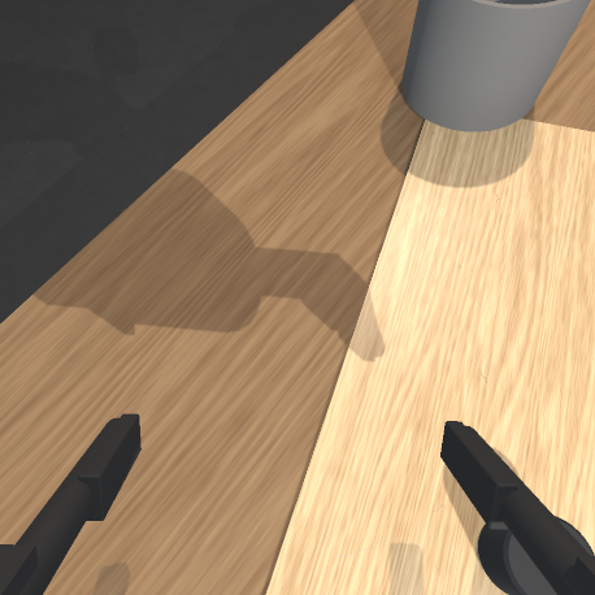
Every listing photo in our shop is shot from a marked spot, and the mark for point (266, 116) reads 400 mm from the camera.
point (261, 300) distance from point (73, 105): 1842 mm
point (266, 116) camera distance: 400 mm
